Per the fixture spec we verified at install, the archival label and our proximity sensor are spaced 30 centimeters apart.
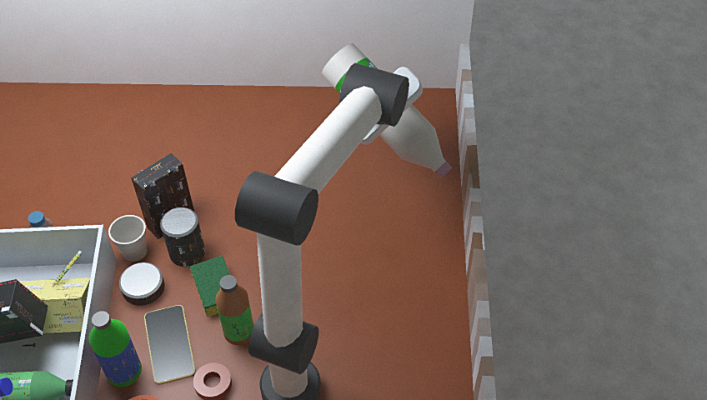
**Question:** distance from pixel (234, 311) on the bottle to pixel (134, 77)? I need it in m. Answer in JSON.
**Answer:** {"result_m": 0.79}

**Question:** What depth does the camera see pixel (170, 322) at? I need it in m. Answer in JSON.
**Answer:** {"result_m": 1.7}

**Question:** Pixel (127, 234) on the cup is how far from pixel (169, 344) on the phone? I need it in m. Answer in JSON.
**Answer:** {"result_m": 0.27}

